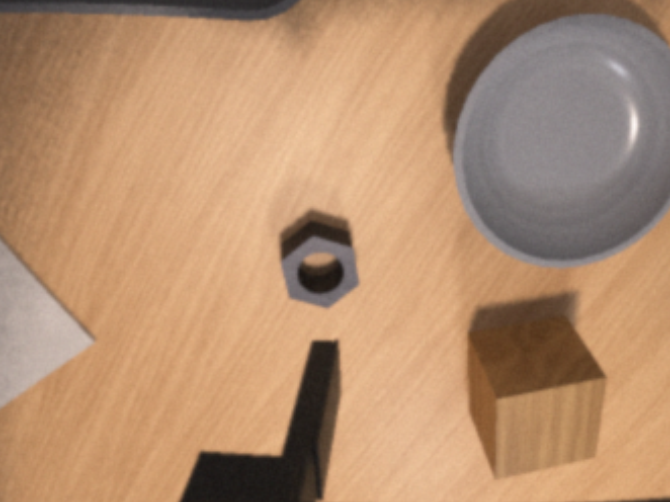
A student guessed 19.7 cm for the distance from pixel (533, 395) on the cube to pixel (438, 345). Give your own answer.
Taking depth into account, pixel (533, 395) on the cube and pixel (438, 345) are 5.1 cm apart.
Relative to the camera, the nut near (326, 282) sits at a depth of 25 cm.
